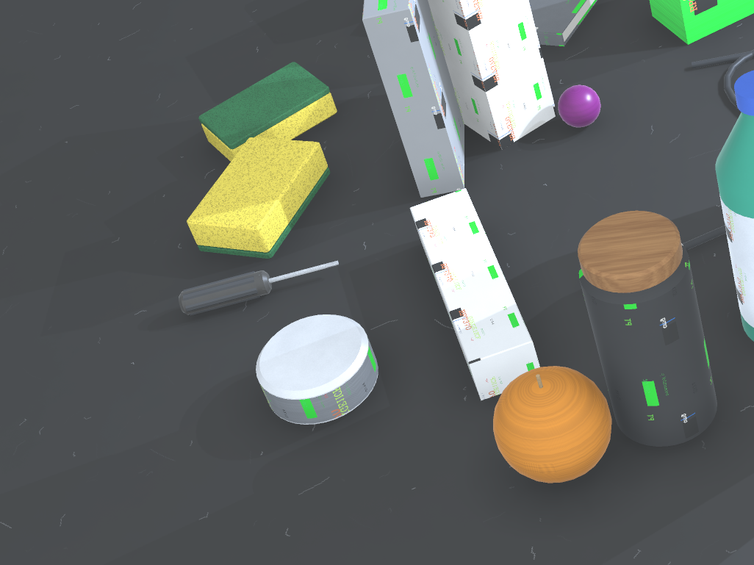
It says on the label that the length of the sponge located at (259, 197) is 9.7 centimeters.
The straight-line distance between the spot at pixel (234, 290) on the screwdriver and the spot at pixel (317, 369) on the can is 12.3 centimeters.
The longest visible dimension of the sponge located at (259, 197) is 9.7 centimeters.
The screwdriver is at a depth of 99.5 centimeters.
